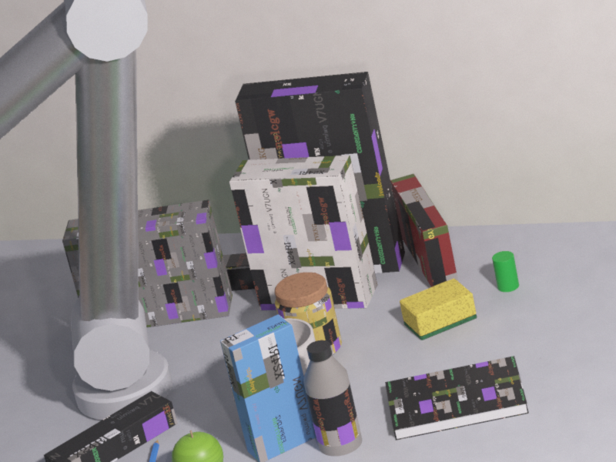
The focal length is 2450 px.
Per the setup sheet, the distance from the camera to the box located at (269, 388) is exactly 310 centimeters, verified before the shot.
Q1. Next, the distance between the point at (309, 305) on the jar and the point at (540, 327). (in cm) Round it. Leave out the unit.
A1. 31

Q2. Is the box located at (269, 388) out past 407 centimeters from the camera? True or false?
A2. false

